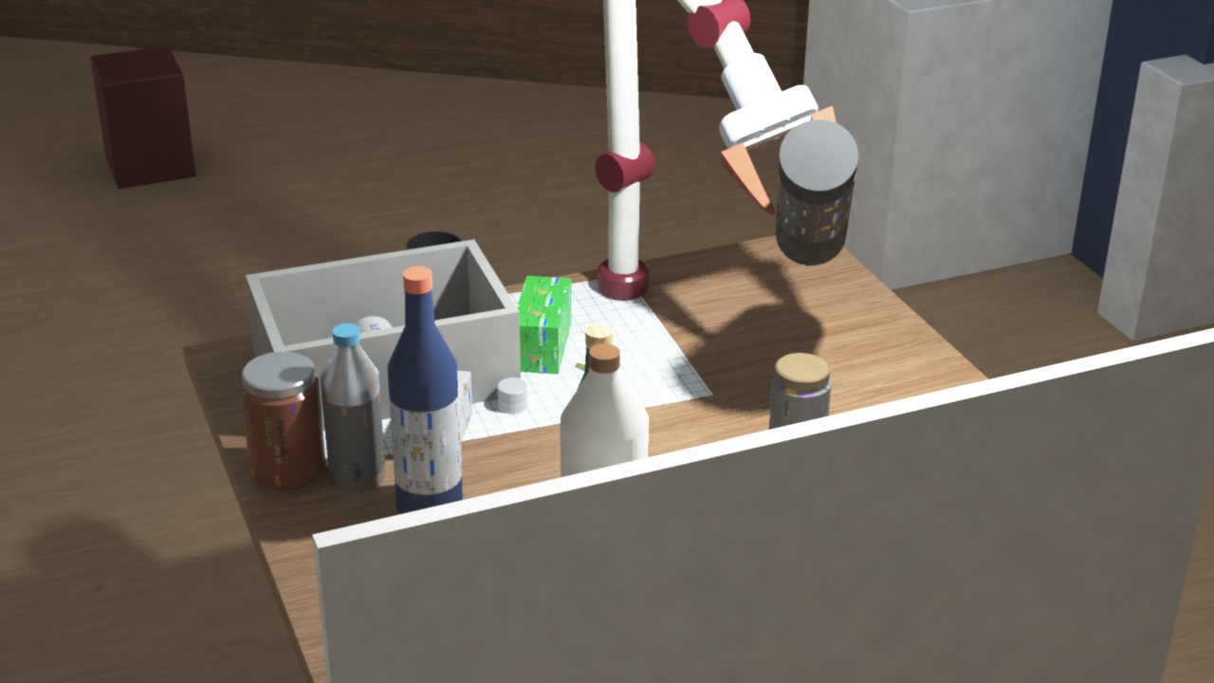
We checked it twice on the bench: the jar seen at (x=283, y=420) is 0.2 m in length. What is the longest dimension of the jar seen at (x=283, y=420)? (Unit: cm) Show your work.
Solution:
Physical size = 20.0 cm, as given
There's nothing to calculate: the length is 20.0 cm.
